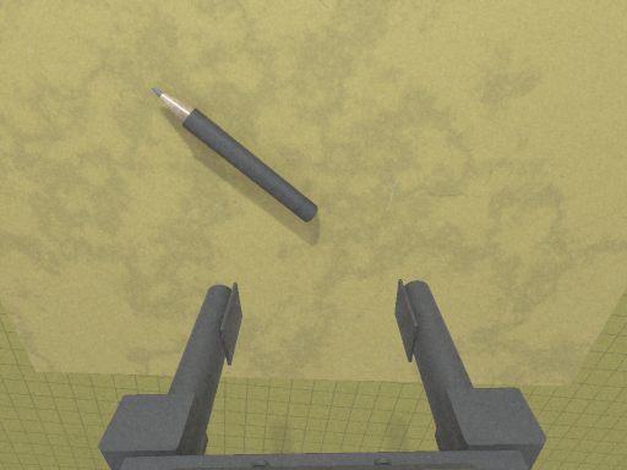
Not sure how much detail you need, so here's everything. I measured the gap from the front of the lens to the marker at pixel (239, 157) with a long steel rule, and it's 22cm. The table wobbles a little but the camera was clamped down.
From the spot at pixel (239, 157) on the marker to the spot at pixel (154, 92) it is 6cm.
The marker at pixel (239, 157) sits 22cm from the camera.
